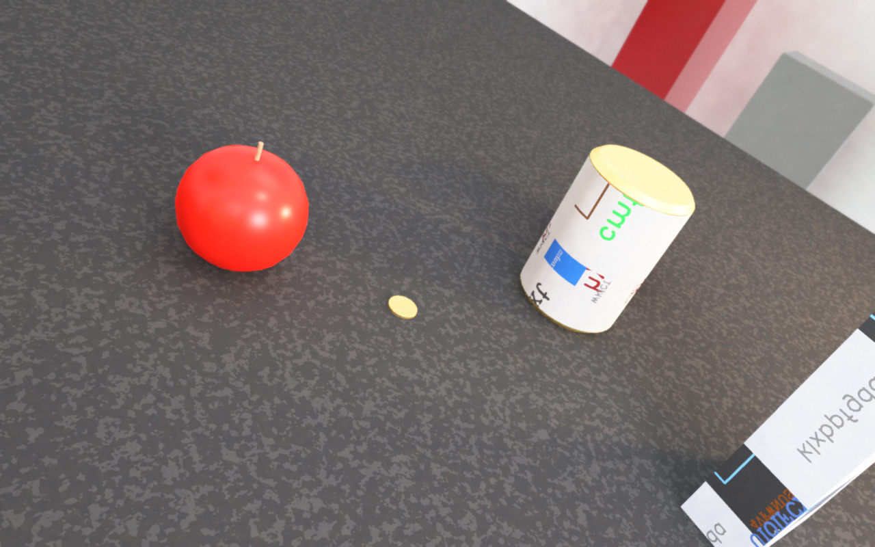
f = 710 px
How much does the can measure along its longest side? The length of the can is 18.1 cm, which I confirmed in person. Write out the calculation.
Real size: about 18.1 cm, as given
No estimate is needed, so the answer is 18.1 cm.
